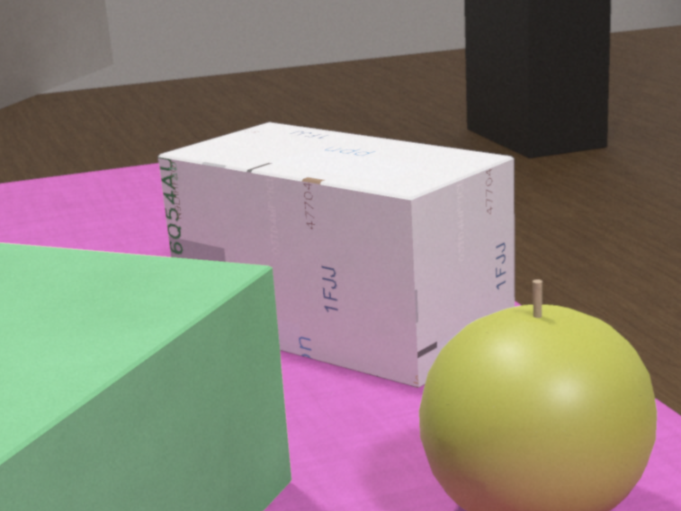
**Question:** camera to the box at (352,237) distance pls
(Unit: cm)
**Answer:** 45.3 cm

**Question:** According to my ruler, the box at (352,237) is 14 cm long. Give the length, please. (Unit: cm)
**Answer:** 14 cm

